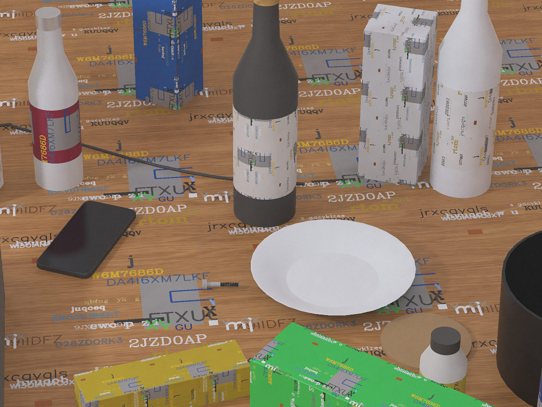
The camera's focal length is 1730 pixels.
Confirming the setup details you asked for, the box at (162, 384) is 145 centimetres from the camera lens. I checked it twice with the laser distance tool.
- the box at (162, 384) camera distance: 145 centimetres
